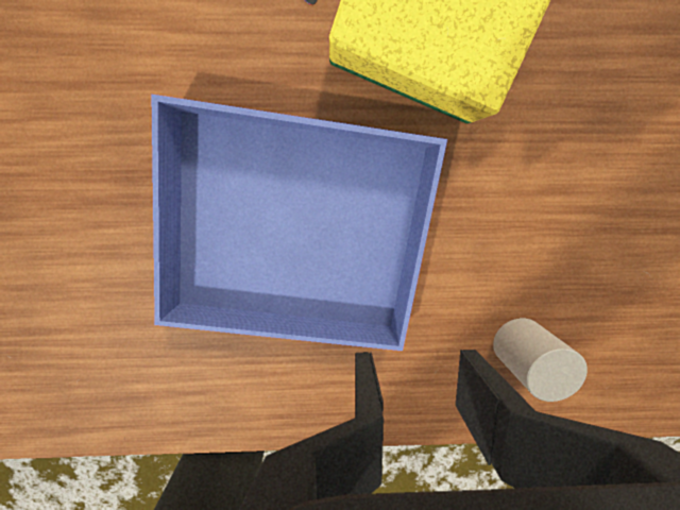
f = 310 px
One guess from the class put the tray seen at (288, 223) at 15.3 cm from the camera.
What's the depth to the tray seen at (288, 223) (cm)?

20.7 cm

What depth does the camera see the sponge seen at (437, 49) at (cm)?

15.5 cm

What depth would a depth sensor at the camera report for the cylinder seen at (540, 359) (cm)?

19.4 cm

